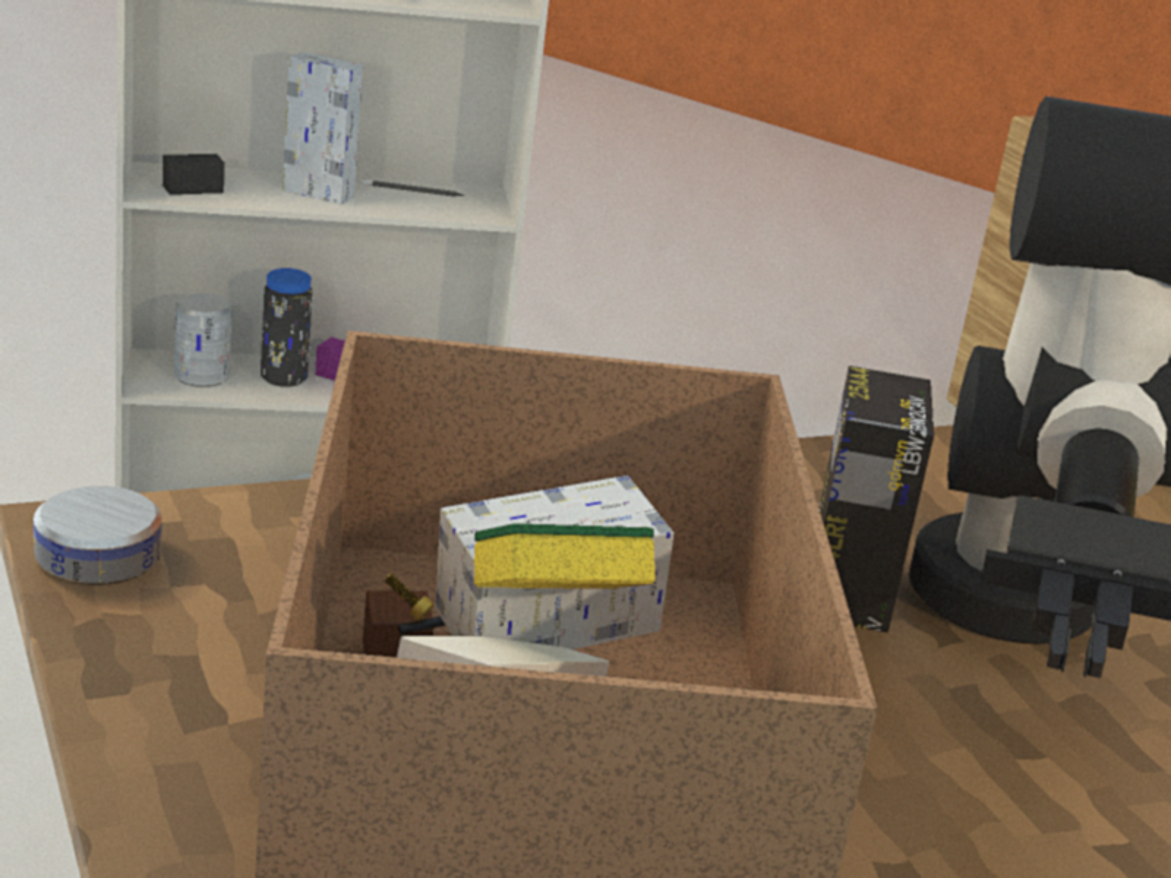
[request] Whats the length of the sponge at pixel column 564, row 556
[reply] 10.1 cm
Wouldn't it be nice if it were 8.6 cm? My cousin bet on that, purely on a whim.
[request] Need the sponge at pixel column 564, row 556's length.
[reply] 10.1 cm
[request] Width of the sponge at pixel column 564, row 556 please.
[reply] 3.5 cm
